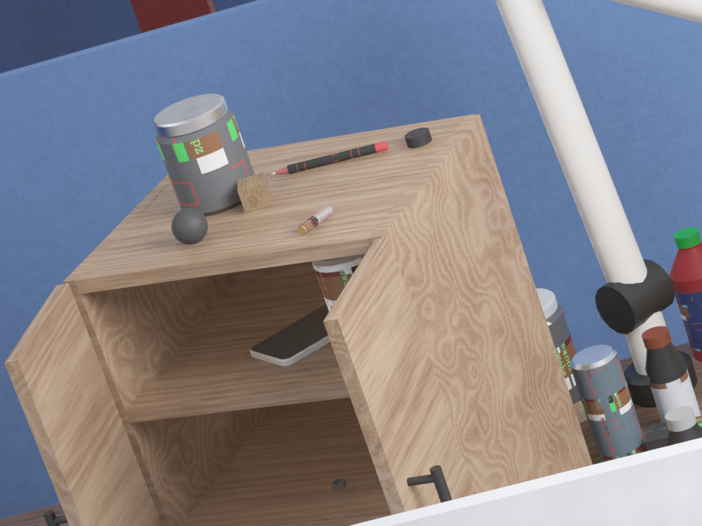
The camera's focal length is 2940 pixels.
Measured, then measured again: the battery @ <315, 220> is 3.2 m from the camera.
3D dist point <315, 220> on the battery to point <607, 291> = 0.6 m
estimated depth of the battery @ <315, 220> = 3.2 m
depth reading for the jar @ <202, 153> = 3.3 m
